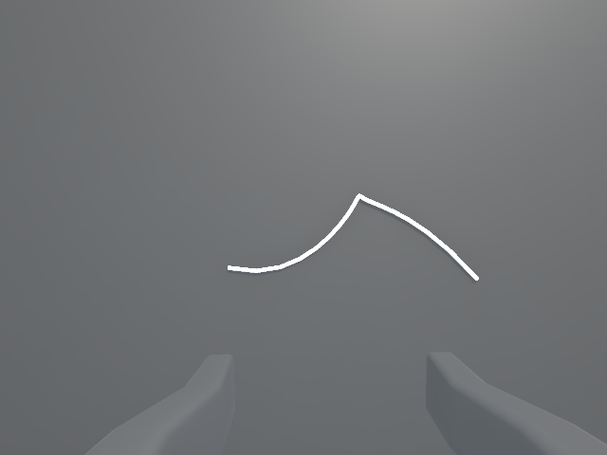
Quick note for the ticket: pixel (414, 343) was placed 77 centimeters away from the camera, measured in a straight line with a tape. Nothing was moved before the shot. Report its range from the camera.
77 centimeters.
